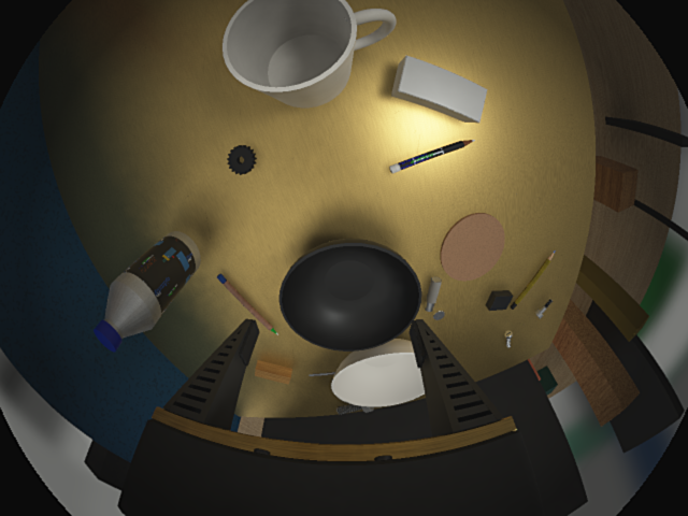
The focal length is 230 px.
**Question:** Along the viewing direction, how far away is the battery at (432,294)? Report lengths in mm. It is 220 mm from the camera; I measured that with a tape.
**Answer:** 220

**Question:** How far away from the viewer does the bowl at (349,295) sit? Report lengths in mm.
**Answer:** 228

